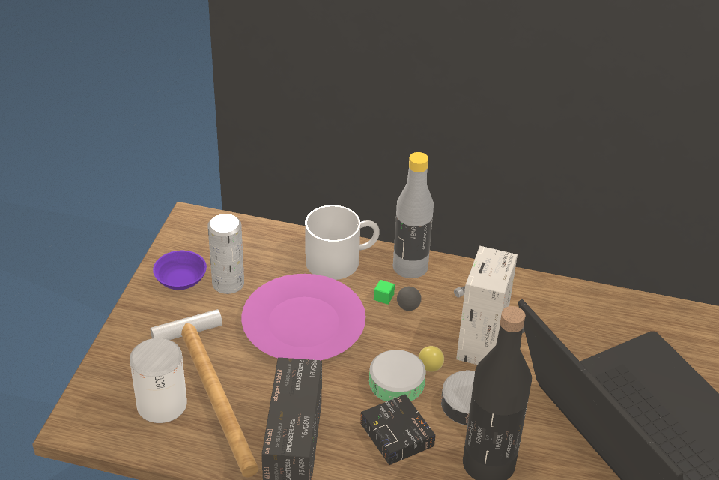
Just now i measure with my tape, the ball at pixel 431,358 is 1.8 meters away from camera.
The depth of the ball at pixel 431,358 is 1.8 meters.
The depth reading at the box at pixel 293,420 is 1.62 meters.
